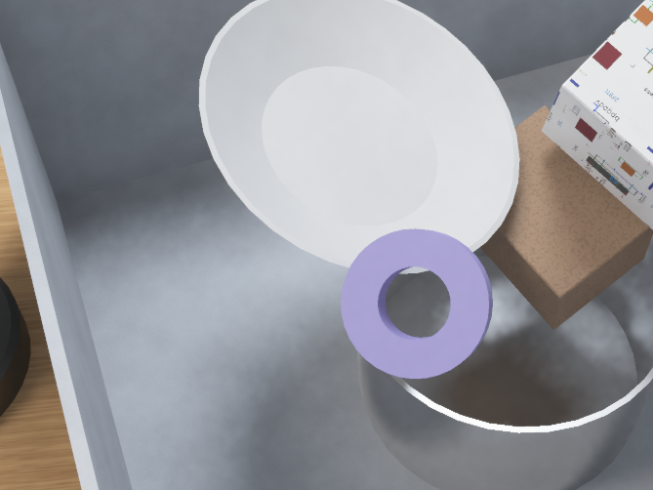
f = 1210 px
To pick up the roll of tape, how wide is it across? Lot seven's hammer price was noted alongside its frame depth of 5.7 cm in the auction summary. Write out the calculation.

Depth ≈ 52.2 cm
Edge pixels: (341, 303), (492, 303)
Size in pixels = 492 - 341 = 151 px
Actual size = depth × size in pixels / focal length = 52.2 × 151 / 1210 = 6.5 cm
